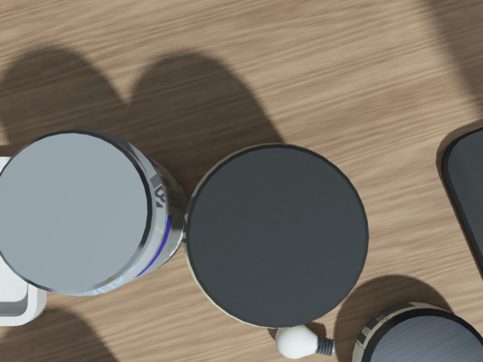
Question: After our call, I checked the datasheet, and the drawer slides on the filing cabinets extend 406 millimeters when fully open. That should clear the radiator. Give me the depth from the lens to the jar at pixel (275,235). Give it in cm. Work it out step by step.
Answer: True size ≈ 8.2 cm
Opposite edges: (208, 298), (342, 172)
Apparent size = √((342 − 208)² + (298 − 172)²) = 184 px
Focal length ≈ 530 px
Distance = focal length × true size / apparent size = 530 × 8.2 / 184 = 23.6 cm
